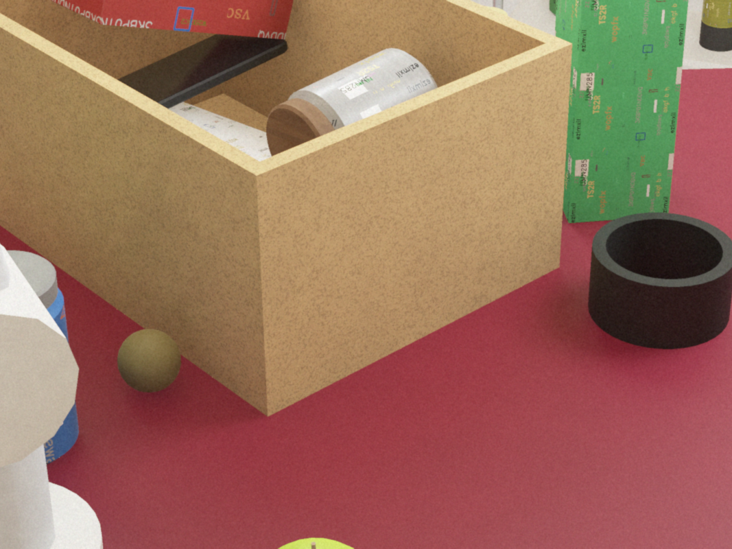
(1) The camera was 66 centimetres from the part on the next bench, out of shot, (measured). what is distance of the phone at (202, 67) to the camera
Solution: 131.4 centimetres
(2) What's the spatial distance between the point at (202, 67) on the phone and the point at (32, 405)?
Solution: 49.3 centimetres
